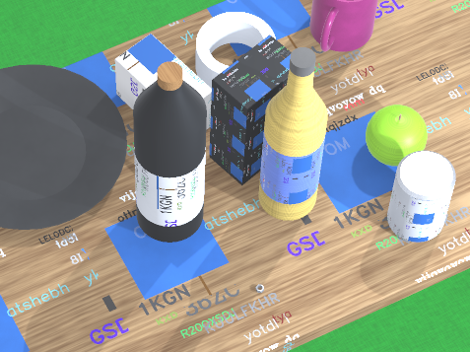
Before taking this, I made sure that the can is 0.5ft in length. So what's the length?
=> 0.5ft
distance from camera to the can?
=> 8.7ft
